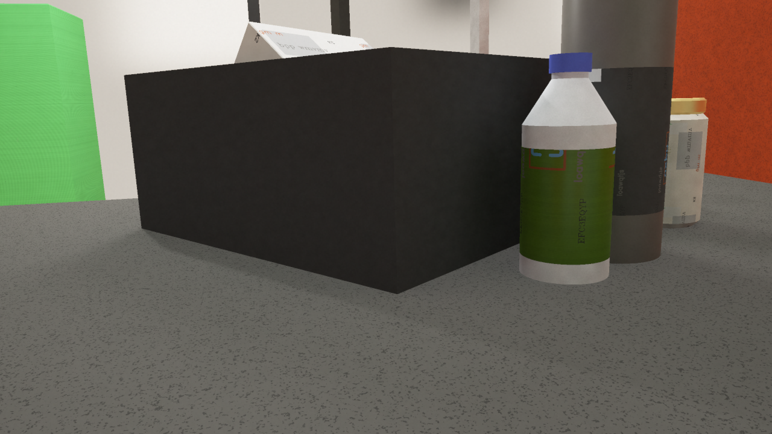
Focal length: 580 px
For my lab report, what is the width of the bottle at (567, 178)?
6.5 centimeters
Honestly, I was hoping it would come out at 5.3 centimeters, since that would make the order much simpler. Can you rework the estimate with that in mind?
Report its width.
6.5 centimeters
